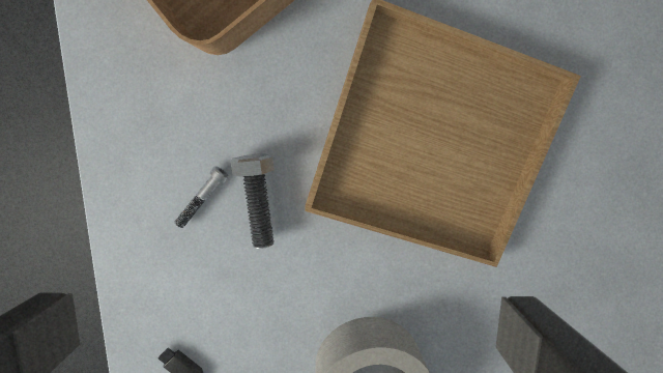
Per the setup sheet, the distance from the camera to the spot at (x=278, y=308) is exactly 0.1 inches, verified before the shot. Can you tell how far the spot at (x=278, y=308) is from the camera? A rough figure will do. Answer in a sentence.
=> About 14 inches, going by the photo. Is 0.1 inches a typo?
